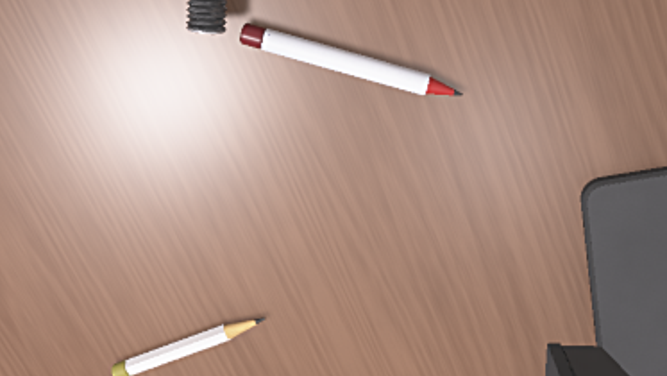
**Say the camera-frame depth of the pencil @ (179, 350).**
~426 millimetres

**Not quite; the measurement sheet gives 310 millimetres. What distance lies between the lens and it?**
310 millimetres

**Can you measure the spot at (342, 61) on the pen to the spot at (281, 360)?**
~117 millimetres

